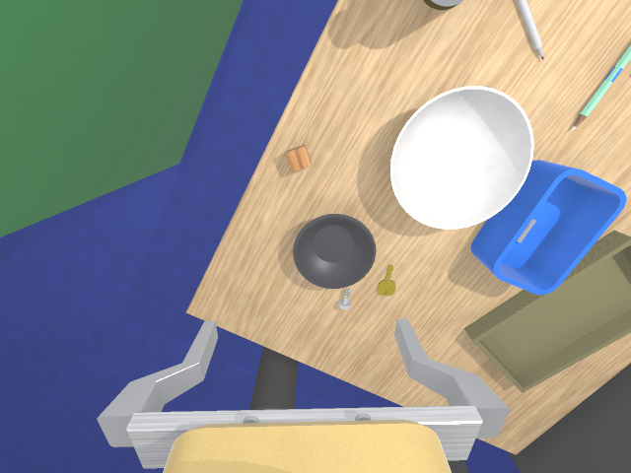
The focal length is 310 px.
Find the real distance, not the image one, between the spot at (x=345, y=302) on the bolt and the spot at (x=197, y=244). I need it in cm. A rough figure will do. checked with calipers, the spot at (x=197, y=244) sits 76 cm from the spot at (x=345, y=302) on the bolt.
76
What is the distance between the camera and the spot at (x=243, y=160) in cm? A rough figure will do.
94
